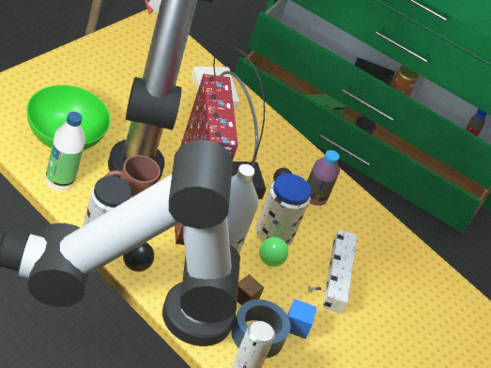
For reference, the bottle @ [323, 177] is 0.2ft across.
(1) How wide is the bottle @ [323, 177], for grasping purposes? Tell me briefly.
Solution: 0.2ft
